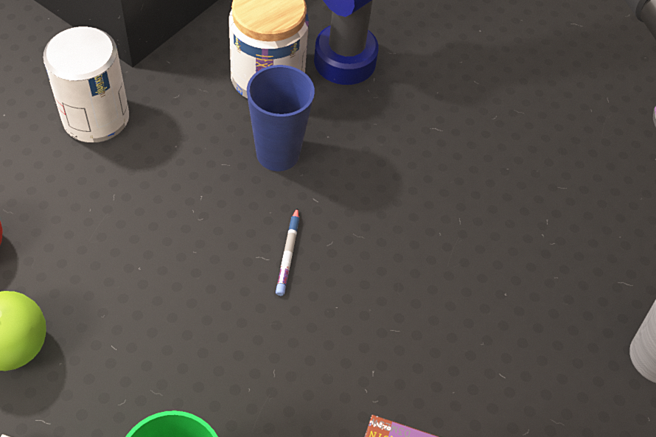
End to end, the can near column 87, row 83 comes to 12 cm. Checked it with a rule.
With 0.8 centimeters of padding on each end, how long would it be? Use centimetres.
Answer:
13.6
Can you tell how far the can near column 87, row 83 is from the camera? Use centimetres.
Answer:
81.2
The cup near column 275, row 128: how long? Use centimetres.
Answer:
11.2
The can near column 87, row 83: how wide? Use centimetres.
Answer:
7
